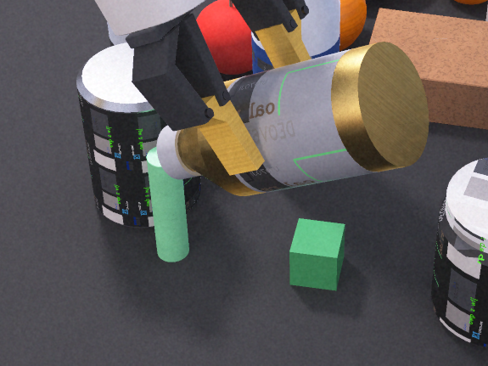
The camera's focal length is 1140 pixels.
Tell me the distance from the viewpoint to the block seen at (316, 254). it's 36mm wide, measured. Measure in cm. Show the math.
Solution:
Actual size ≈ 3.6 cm (your figure)
Edges: (289, 250), (343, 257)
Apparent size = sqrt((343 - 289)^2 + (257 - 250)^2) = 54 px
Distance = focal length * actual size / apparent size = 1140 * 3.6 / 54 = 76.0 cm
